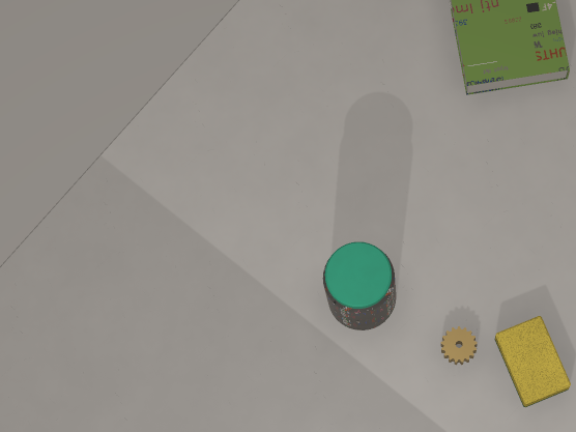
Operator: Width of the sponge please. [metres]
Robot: roughly 0.06 m
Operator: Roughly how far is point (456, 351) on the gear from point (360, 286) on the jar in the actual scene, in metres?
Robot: roughly 0.17 m
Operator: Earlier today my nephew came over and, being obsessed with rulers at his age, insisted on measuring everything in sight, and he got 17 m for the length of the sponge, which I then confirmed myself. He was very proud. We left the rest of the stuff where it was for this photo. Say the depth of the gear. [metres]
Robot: roughly 2.08 m
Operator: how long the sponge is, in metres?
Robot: About 0.1 m, going by the photo. Is 17 m a typo?
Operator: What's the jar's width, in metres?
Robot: roughly 0.08 m
